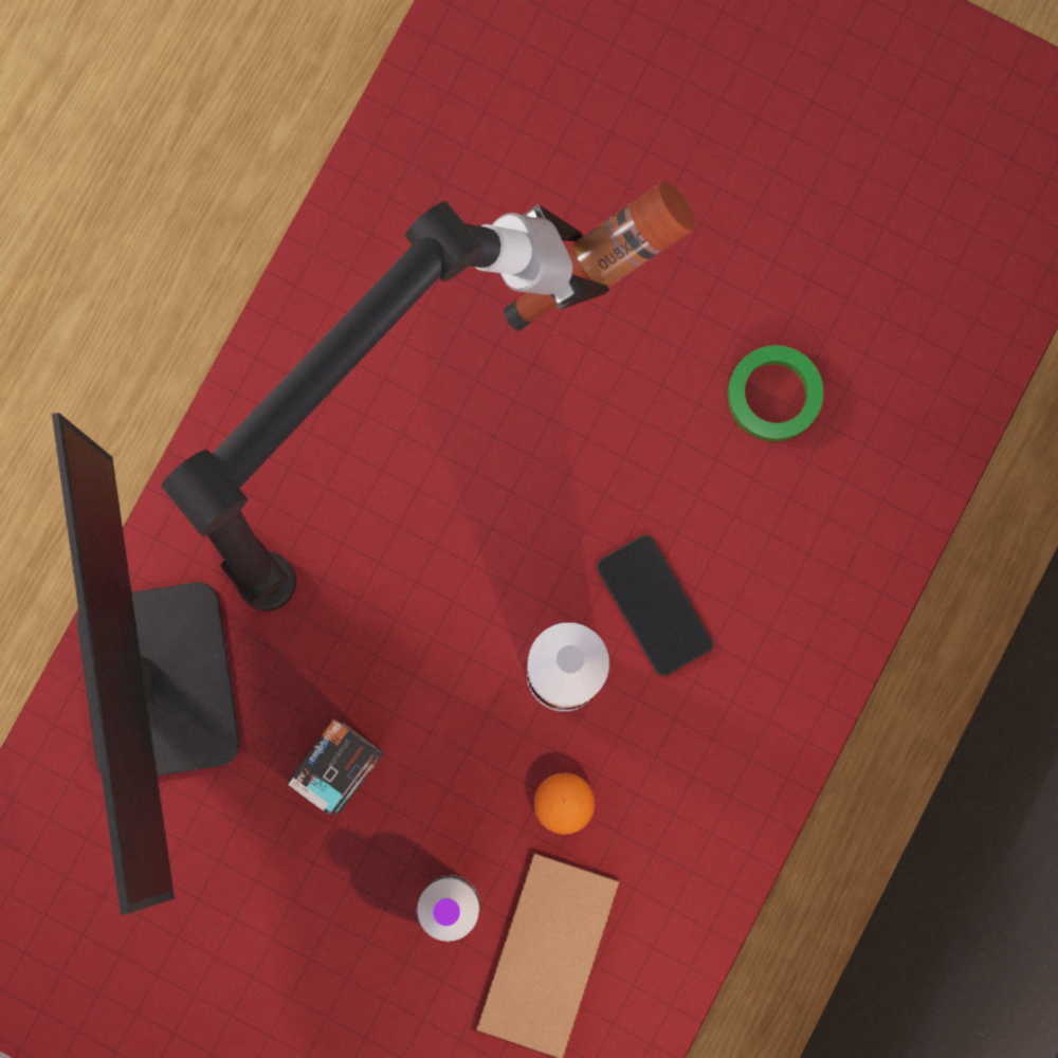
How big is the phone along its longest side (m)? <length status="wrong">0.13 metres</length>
0.16
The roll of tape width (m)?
0.11
